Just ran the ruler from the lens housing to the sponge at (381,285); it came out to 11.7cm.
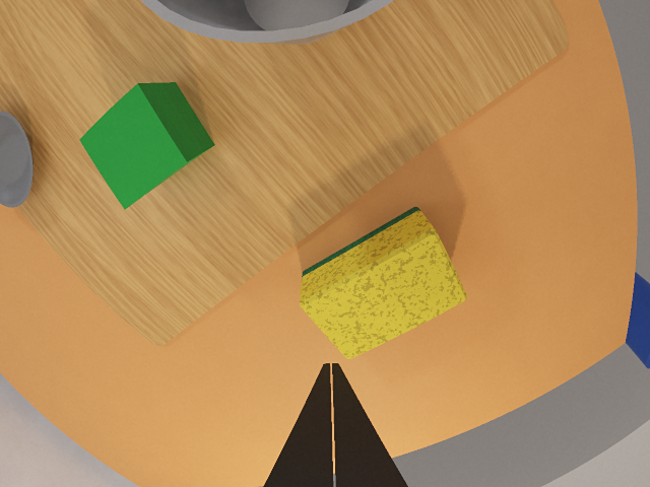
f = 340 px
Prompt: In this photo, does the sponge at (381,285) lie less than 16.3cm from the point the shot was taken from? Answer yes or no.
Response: Yes.

